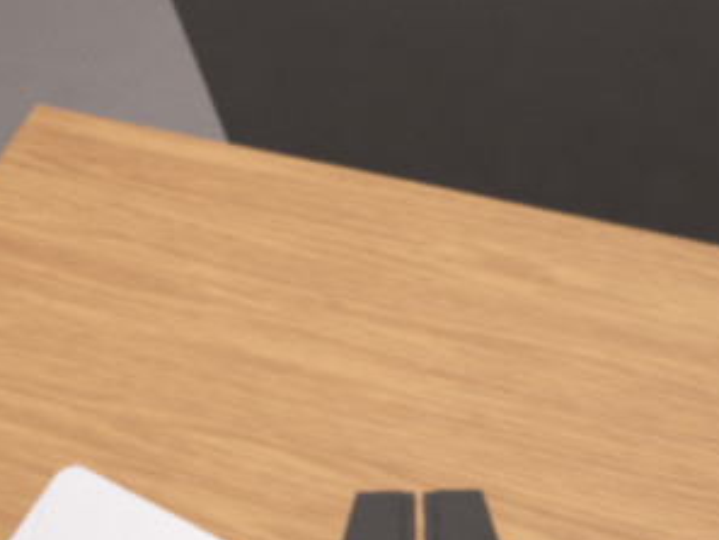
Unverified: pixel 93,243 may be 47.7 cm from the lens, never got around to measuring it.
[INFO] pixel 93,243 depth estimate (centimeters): 52.3
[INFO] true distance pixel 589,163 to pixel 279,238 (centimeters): 35
